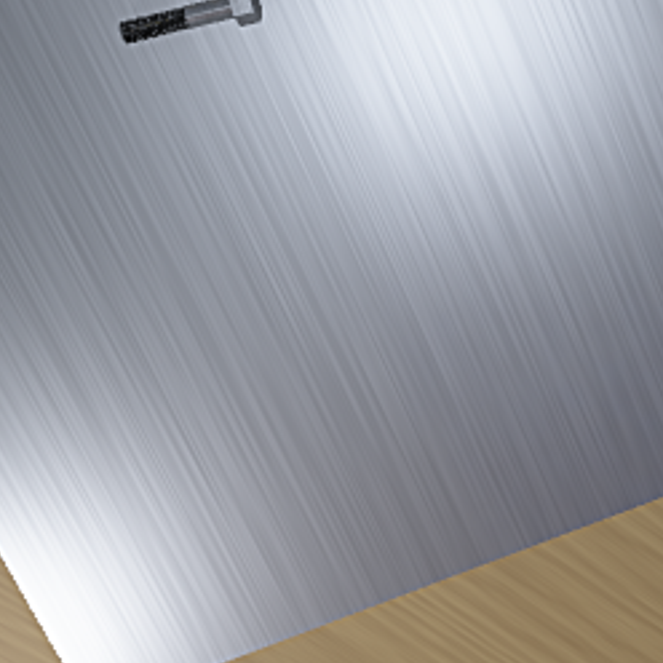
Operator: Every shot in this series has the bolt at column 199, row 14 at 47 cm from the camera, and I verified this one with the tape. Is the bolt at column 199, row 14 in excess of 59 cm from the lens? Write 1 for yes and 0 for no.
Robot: 0
